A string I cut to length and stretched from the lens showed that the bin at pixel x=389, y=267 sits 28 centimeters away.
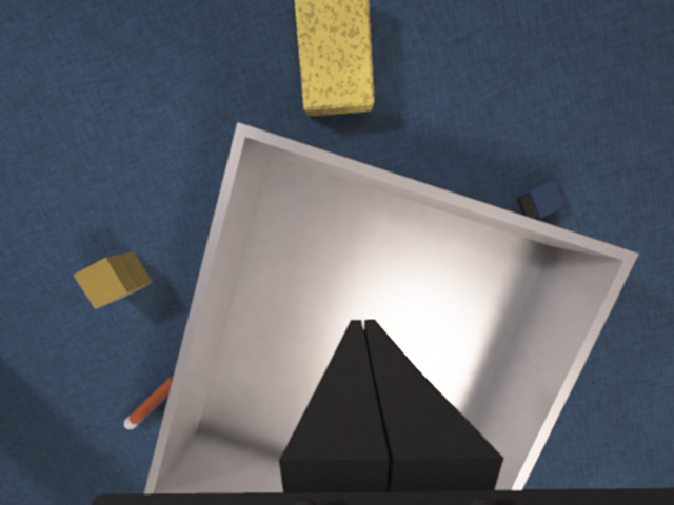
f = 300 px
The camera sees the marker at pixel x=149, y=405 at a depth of 30.1 centimeters.
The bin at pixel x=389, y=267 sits 28 centimeters from the camera.
